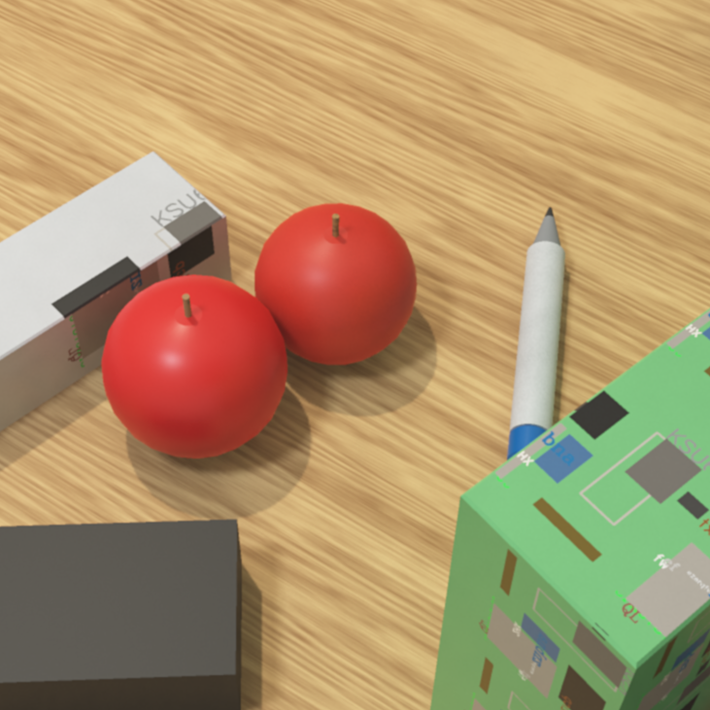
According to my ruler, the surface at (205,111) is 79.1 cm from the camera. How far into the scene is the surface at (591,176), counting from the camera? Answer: 76.6 cm.
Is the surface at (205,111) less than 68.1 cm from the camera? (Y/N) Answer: N.
